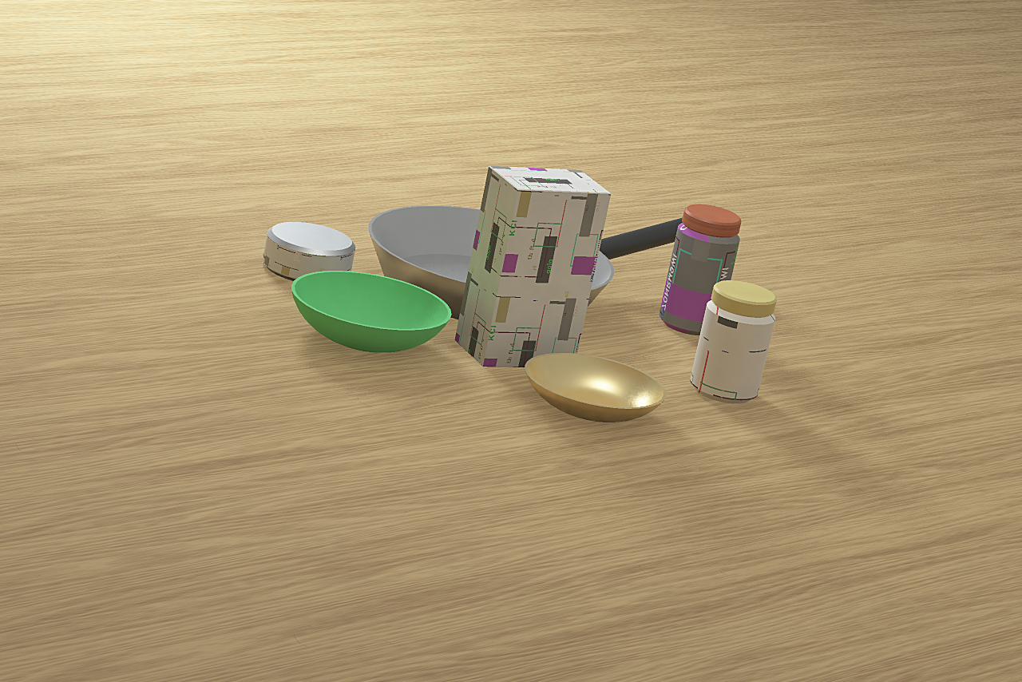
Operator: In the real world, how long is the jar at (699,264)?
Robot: Roughly 0.4 feet.
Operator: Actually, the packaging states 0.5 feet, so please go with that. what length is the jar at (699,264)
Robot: 0.5 feet.
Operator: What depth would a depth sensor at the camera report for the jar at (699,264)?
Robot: The depth is 12.5 feet.
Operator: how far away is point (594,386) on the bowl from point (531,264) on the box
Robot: I get 0.5 feet.
